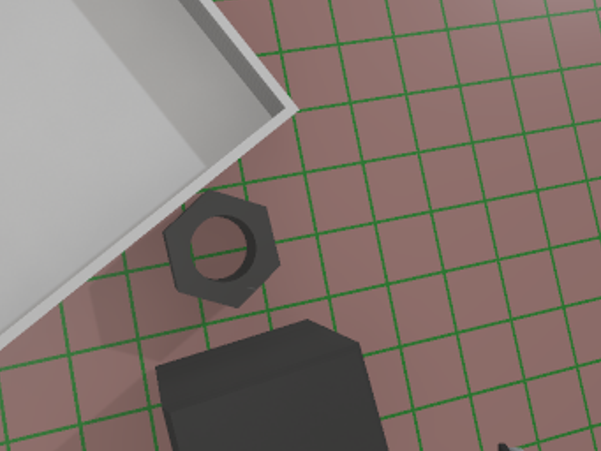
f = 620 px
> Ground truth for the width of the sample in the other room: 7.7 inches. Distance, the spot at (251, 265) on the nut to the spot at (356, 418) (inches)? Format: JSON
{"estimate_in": 1.7}
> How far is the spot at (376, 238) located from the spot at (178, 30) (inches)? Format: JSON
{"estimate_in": 3.1}
